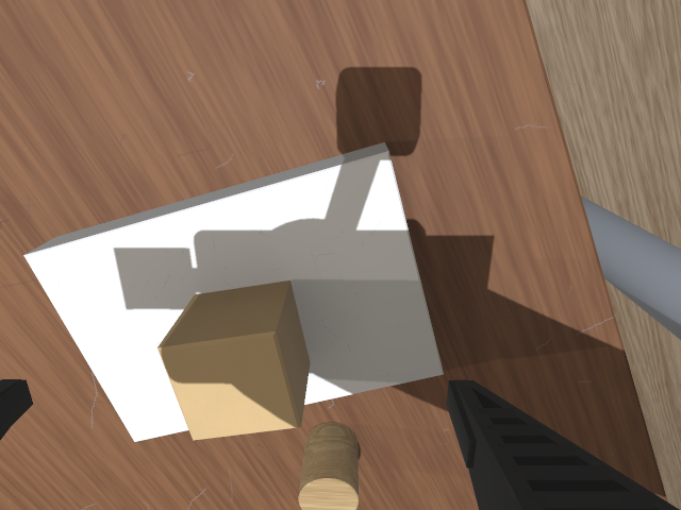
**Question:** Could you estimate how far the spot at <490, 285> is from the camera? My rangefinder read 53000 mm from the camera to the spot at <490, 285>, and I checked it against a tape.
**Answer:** It looks closer to 247 mm, so I'd double-check that 53000 mm.

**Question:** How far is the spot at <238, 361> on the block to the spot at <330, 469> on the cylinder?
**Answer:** 113 mm

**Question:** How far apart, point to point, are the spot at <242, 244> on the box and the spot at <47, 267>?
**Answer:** 96 mm

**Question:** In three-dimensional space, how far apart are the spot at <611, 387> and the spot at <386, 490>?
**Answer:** 159 mm

